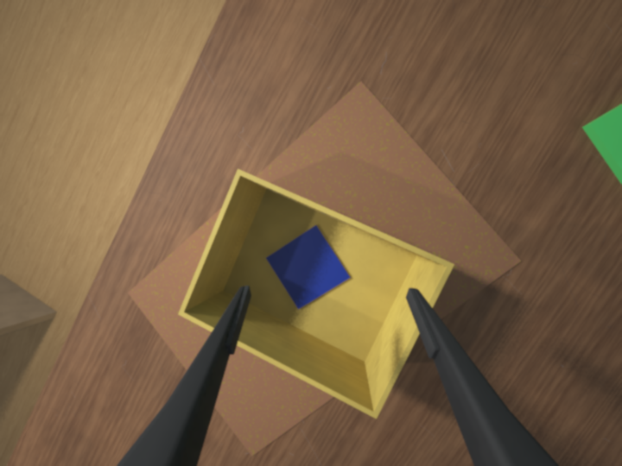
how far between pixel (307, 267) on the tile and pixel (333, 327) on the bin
6.4 centimeters
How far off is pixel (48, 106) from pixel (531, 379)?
205.5 centimeters
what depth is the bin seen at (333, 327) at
22.7 centimeters
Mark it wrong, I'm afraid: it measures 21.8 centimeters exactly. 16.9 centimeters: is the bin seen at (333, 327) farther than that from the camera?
yes
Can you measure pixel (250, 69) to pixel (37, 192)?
167.9 centimeters
